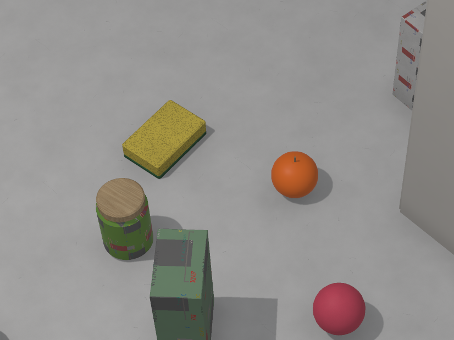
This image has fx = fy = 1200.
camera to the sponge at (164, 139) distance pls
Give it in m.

1.69

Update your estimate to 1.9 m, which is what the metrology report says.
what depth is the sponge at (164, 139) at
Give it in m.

1.9

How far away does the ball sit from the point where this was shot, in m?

1.67

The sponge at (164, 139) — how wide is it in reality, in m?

0.08

